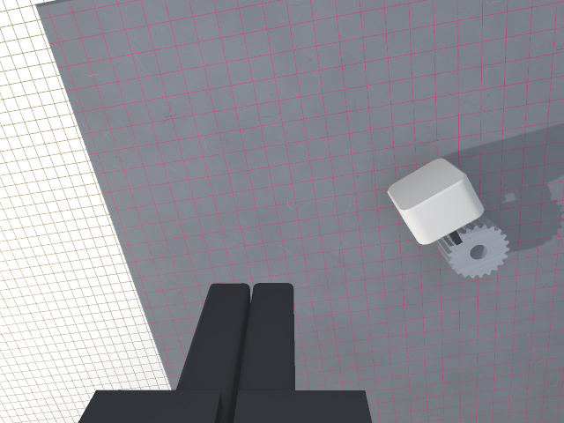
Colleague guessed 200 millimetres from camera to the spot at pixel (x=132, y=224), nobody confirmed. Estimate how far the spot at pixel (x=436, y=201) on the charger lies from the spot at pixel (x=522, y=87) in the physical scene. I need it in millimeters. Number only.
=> 91
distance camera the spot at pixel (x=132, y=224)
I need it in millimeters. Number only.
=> 279
